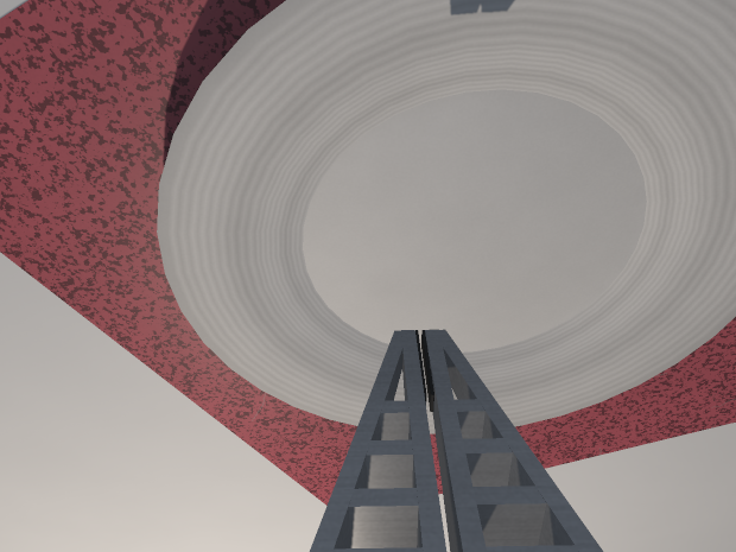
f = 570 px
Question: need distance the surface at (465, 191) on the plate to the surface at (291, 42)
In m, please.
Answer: 0.07

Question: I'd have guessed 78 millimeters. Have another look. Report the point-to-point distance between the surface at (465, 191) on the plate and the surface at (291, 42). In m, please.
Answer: 0.07

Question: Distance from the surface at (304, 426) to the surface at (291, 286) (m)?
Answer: 0.102

